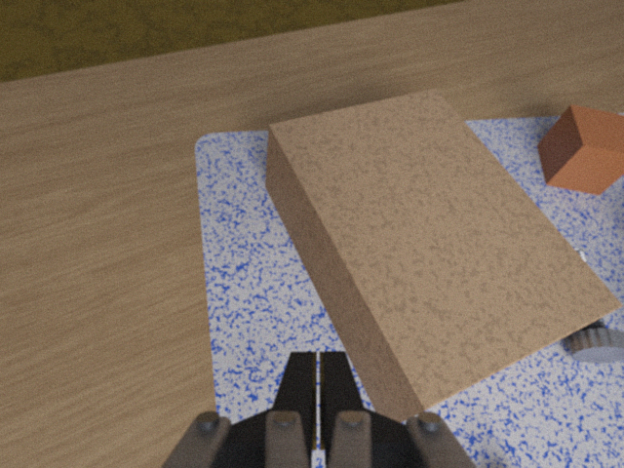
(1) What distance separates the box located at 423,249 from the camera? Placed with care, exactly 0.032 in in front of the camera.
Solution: It looks closer to 8 in, so I'd double-check that 0.032 in.
